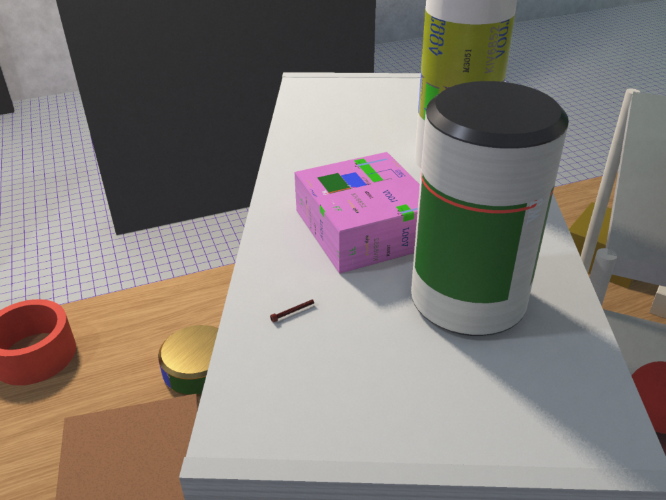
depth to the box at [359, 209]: 16 inches
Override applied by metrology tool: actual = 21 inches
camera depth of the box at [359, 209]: 21 inches
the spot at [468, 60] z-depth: 23 inches
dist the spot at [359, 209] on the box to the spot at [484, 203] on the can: 6 inches
